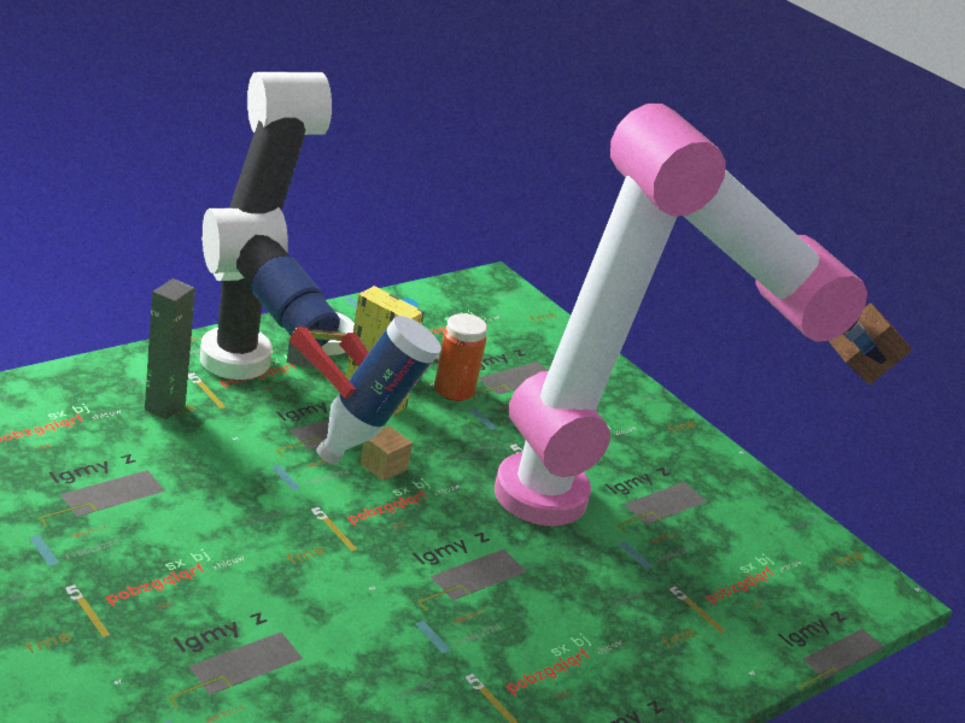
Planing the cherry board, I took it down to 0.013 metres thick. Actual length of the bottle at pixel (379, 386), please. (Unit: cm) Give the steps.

Distance ≈ 170.1 cm
Edge pixels: (324, 460), (423, 326)
Size in pixels = √((423 - 324)² + (460 - 326)²) = 167 px
Focal length ≈ 1450 px
True size = distance × size in pixels / focal length = 170.1 × 167 / 1450 = 19.6 cm
